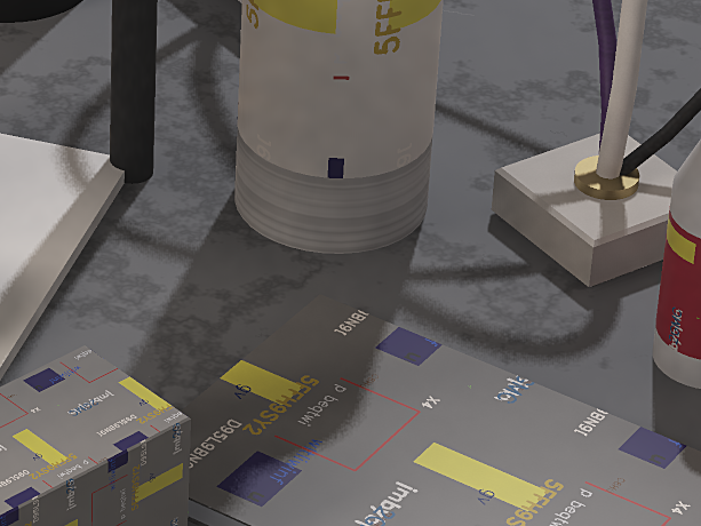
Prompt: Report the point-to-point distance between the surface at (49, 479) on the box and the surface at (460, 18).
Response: 0.51 metres

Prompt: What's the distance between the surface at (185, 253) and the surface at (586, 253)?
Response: 0.18 metres

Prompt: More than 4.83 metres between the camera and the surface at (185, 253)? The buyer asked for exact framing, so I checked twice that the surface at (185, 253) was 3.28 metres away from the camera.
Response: no

